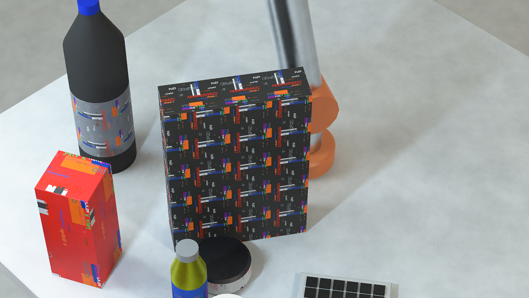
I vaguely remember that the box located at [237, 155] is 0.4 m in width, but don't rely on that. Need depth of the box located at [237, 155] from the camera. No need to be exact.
1.6 m
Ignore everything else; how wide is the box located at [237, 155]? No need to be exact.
0.2 m
